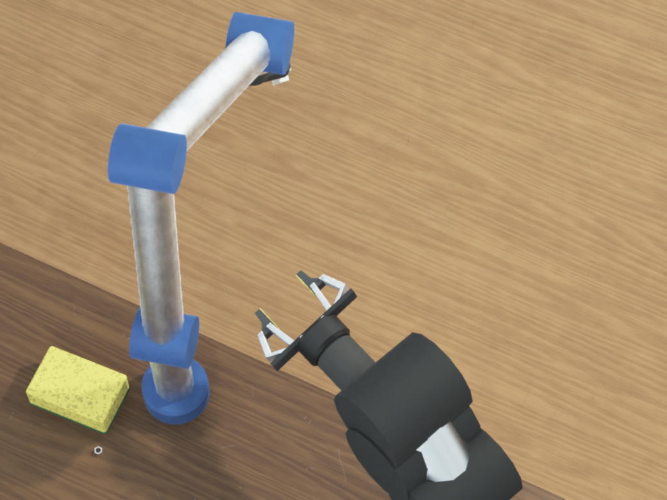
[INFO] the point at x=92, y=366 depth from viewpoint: 2.68 m
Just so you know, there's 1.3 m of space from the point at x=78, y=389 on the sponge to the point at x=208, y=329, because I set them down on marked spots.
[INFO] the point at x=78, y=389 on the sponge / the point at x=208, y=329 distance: 1.3 m
